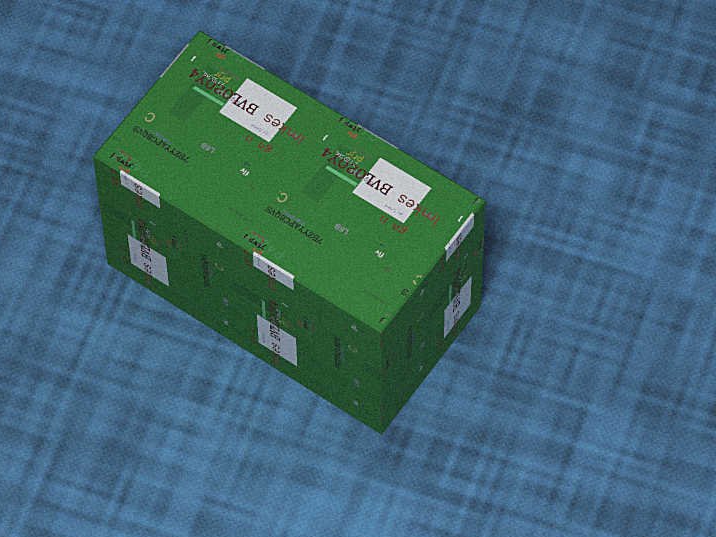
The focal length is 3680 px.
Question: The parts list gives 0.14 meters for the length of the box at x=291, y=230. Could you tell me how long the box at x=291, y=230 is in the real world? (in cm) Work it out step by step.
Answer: True size = 14.0 cm (your figure)
Answer: 14.0 cm
